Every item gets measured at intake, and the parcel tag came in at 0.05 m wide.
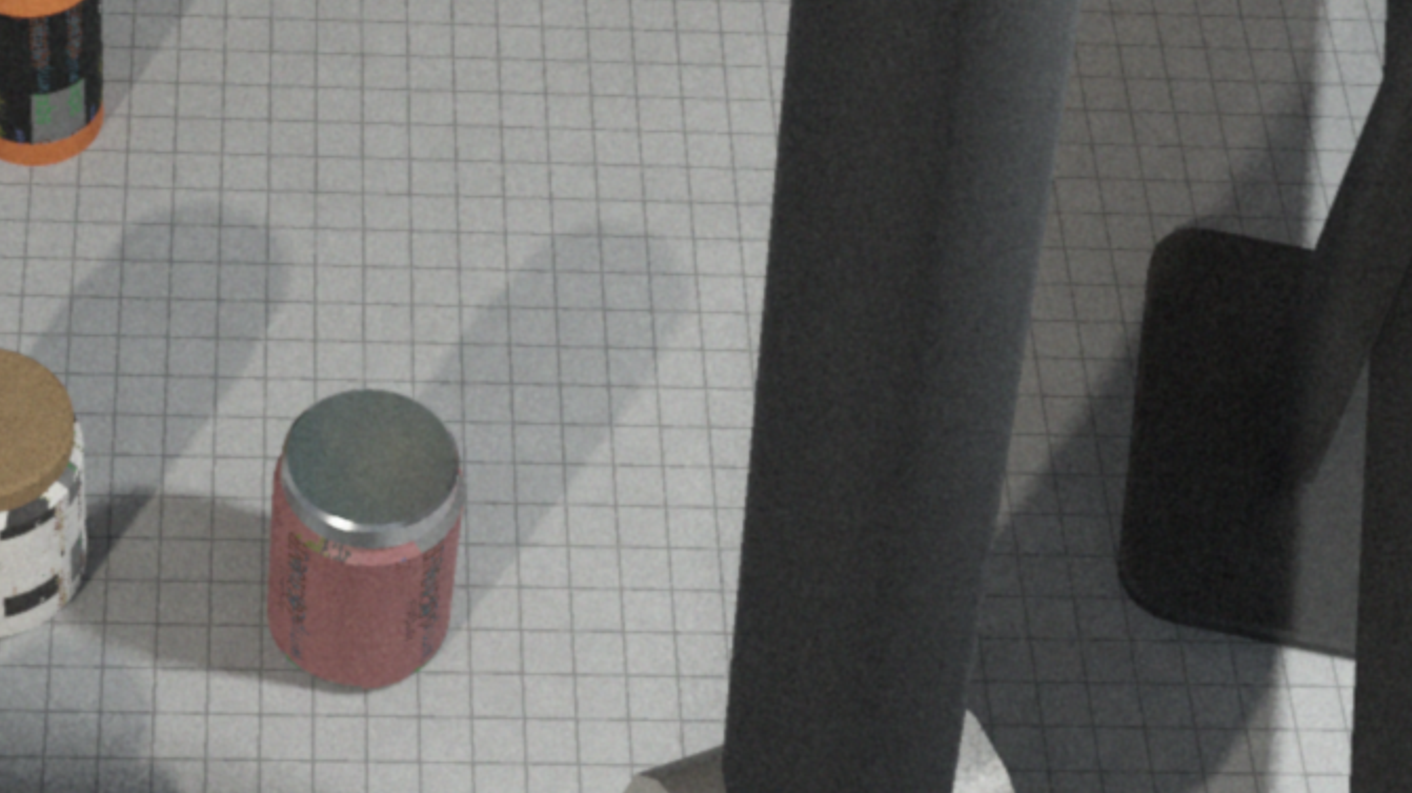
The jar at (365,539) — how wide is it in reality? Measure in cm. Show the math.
Depth ≈ 137.1 cm
Edges: (272, 530), (457, 547)
Size in the image = √((457 − 272)² + (547 − 530)²) = 186 px
Focal length ≈ 3510 px
True size = depth × size in the image ÷ focal length = 137.1 × 186 ÷ 3510 = 7.3 cm
